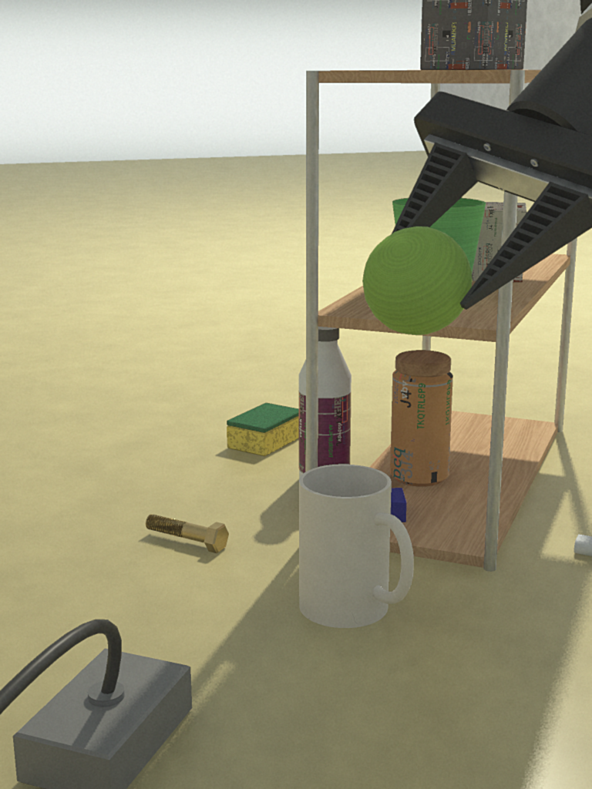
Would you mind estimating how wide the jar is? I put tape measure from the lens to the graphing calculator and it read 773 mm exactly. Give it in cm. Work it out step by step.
Depth ≈ 112.1 cm
Opposite edges: (391, 417), (450, 419)
Apparent size = √((450 − 391)² + (419 − 417)²) = 59 px
Focal length ≈ 1060 px
Physical size = depth × apparent size ÷ focal length = 112.1 × 59 ÷ 1060 = 6.2 cm
